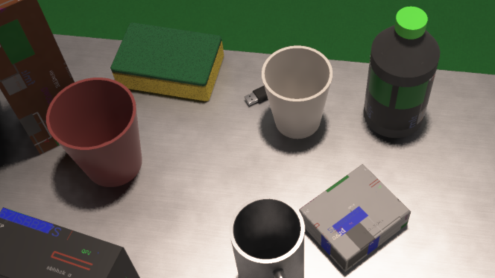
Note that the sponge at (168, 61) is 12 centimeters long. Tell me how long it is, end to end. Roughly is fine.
12 centimeters.
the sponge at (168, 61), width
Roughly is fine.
8 centimeters.
